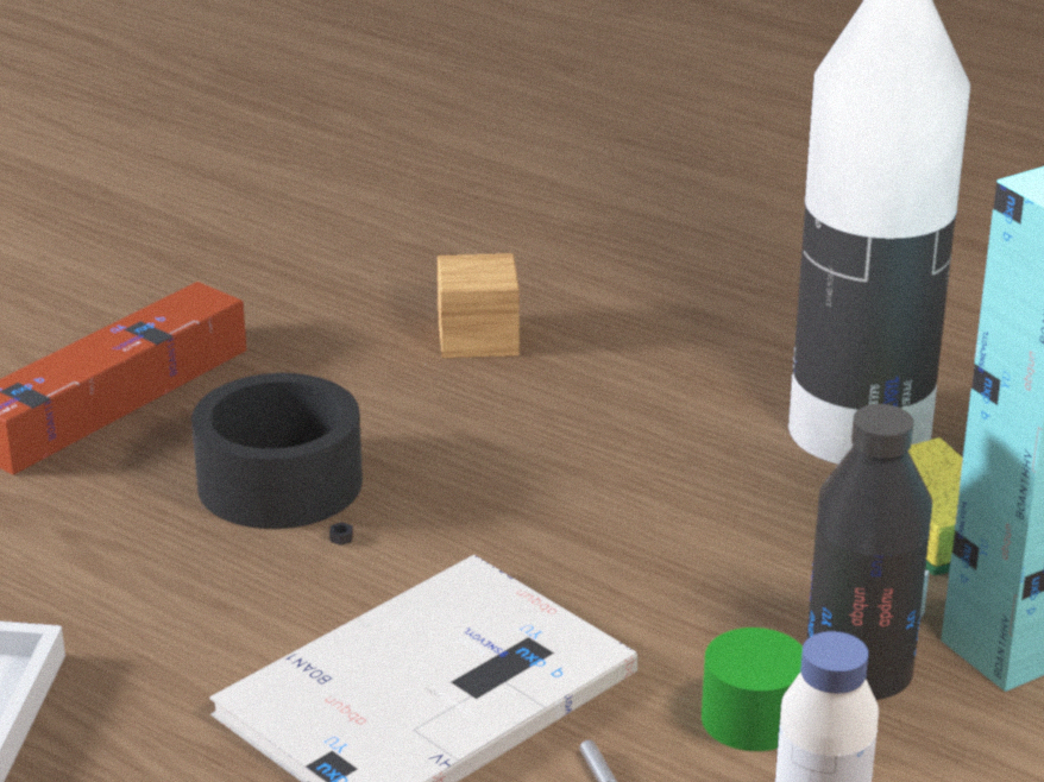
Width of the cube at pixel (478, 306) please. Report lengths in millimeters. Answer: 51
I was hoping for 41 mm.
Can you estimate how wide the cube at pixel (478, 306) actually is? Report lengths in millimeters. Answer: 51
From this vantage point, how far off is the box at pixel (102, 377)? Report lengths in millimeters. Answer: 1404
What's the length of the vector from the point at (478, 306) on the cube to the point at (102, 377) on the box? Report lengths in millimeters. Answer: 244
